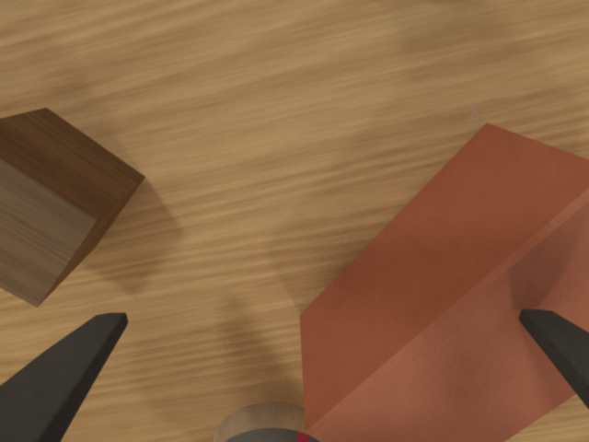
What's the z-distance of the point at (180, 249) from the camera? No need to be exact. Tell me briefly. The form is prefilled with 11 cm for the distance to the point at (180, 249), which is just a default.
Depth: 16 cm.
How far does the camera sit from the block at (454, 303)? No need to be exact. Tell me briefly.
Depth: 10 cm.
